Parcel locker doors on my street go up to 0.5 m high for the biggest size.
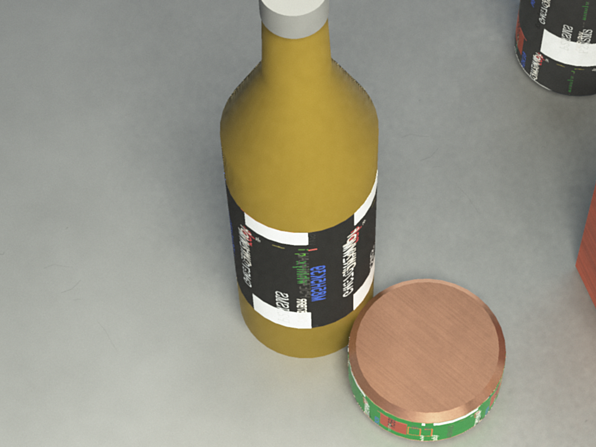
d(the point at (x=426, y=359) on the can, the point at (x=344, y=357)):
0.06 m
